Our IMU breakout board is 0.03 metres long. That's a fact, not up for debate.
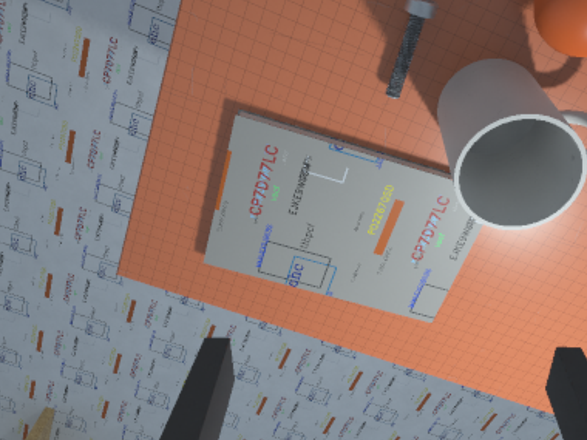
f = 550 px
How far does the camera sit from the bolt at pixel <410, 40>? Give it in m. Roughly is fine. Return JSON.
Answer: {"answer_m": 0.38}
